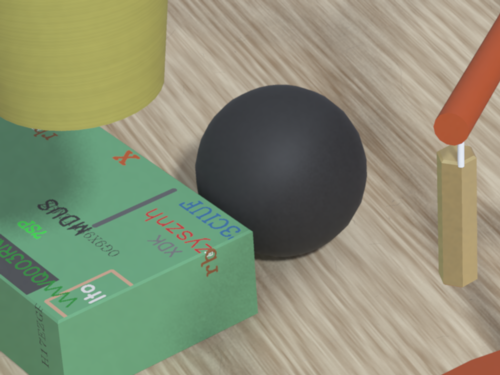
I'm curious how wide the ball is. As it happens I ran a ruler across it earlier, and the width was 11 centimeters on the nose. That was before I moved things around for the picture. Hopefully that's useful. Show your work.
Real size ≈ 11.0 cm (given)
There's nothing to calculate: the width is 11.0 cm.
